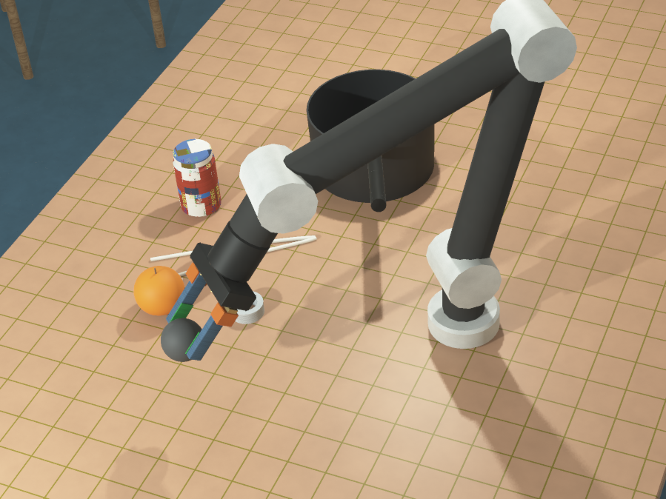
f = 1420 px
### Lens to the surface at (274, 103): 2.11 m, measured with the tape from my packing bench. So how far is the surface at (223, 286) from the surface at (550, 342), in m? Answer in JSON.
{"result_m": 0.42}

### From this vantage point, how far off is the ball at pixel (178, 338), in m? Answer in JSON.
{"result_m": 1.58}

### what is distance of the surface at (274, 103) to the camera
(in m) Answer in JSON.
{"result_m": 2.11}

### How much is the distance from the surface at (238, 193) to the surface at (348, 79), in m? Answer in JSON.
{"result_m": 0.22}

